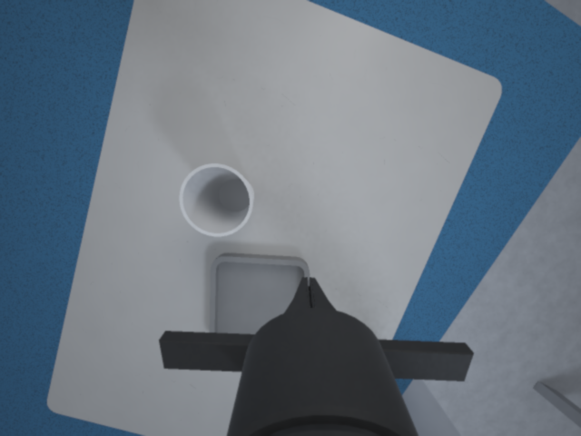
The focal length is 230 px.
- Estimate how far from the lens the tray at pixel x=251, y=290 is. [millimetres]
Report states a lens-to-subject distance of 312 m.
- It looks closer to 312 millimeters, so I'd double-check that 312 m.
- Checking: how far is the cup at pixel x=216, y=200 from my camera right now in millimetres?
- 281 millimeters
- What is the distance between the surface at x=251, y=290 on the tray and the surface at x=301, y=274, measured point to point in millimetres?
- 70 millimeters
